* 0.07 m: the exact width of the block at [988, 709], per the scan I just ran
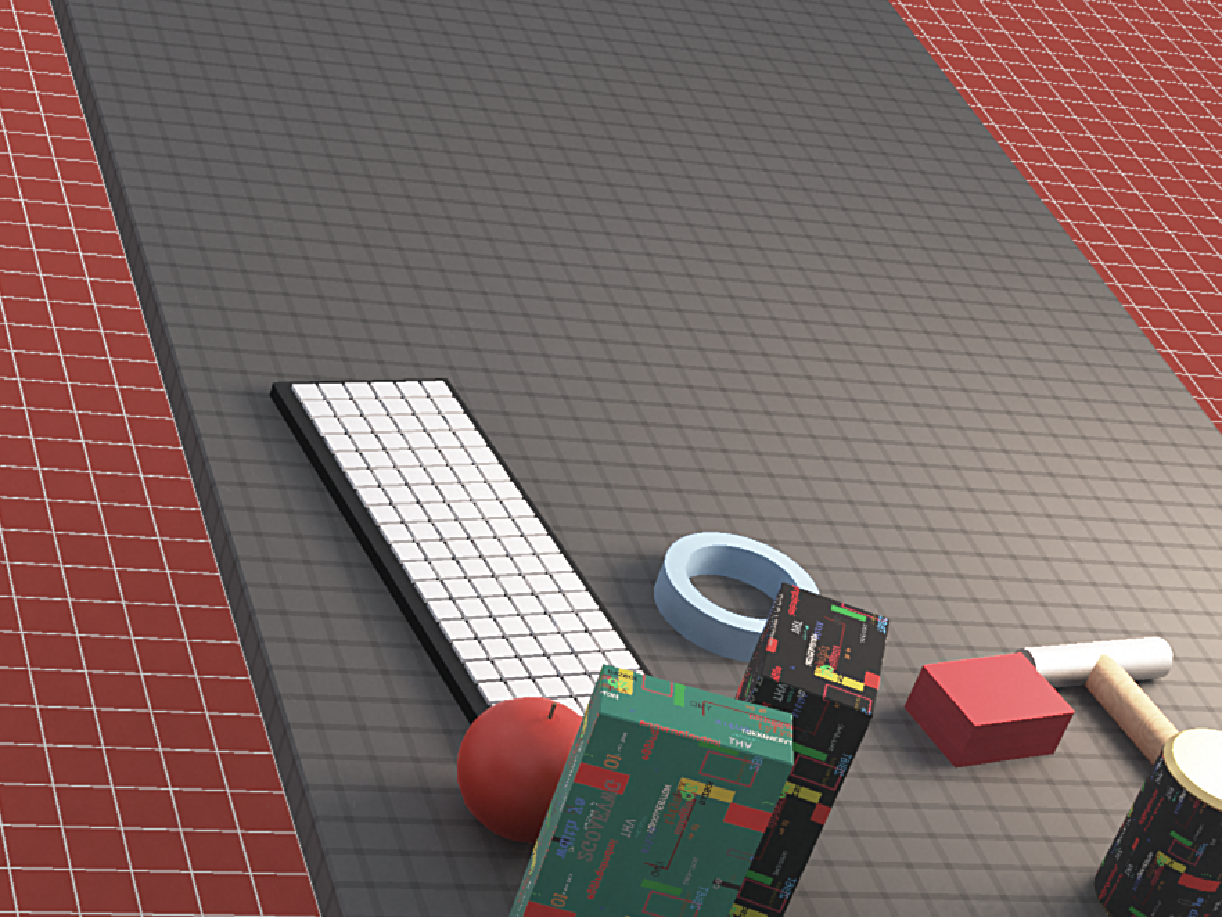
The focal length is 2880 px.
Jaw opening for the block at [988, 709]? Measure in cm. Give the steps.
Real size ≈ 7.0 cm, as given
There's nothing to calculate: the width is 7.0 cm.
